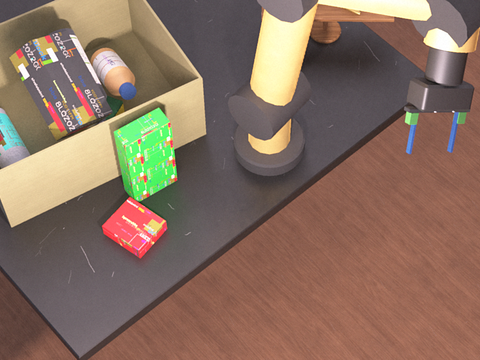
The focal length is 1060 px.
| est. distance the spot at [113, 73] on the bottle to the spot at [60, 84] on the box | 0.17m. |
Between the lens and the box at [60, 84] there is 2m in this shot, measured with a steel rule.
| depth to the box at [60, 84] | 2m. |
